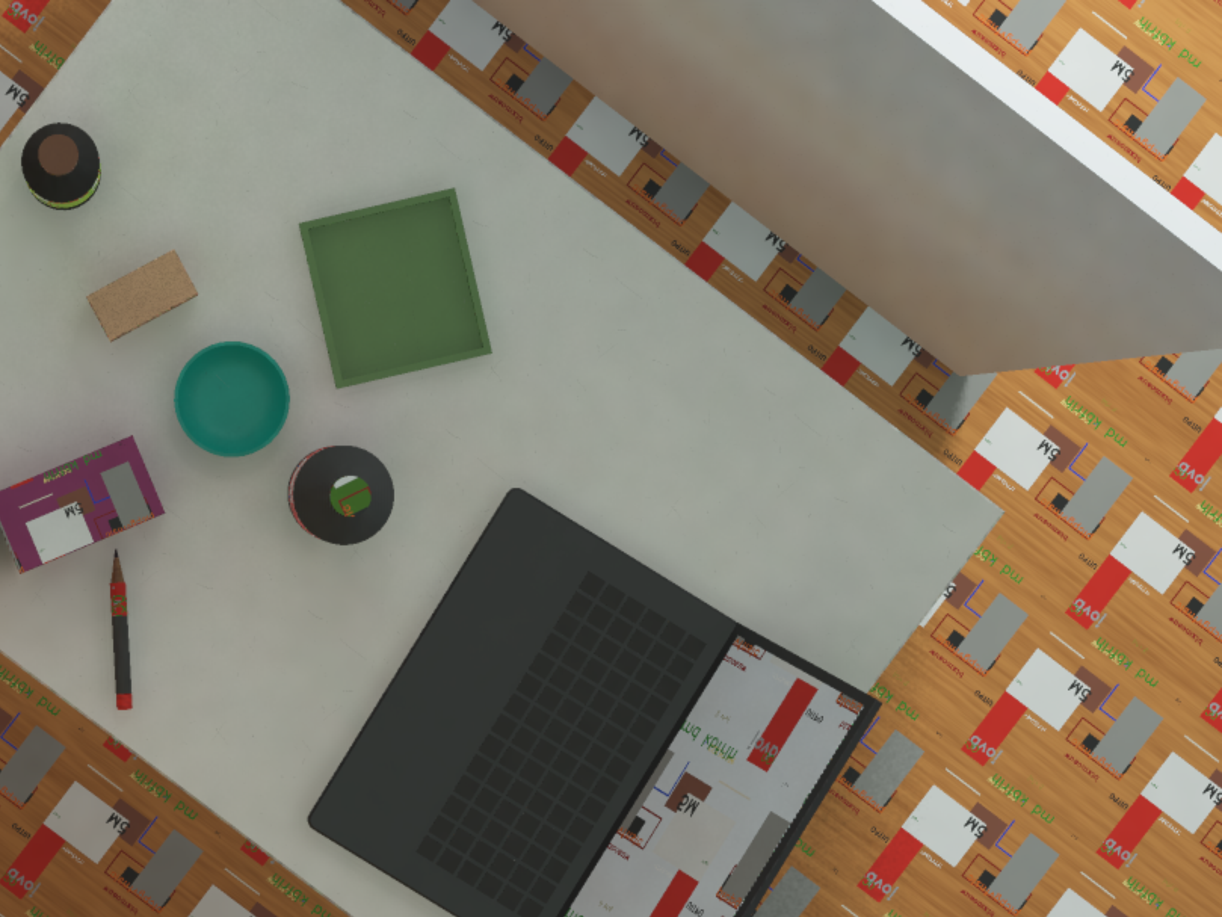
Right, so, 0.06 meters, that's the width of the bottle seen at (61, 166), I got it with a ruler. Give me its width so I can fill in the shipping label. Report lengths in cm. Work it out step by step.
True span = 6.0 cm (from the question)
Answer: 6.0 cm
